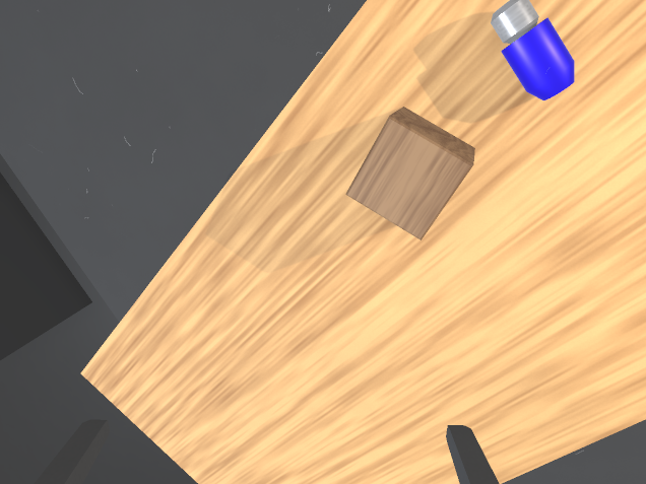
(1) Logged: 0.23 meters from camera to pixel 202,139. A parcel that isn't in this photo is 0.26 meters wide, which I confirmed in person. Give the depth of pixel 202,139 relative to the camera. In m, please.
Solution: The camera is 0.23 meters from pixel 202,139.
